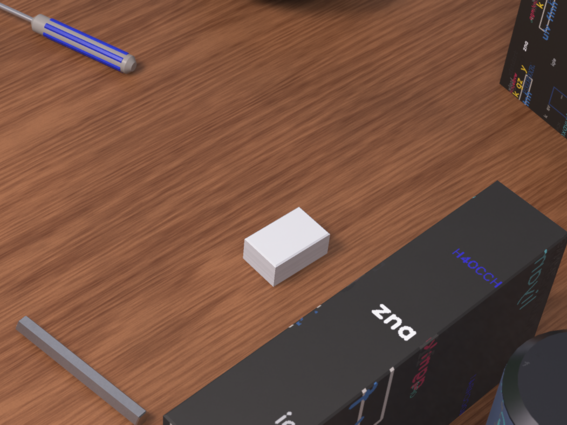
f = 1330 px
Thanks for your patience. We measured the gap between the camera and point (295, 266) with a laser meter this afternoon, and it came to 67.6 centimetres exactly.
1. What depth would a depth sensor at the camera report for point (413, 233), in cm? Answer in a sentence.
The depth is 70.7 centimetres.
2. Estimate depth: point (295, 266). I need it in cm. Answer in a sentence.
I'll go with the given 67.6 centimetres.
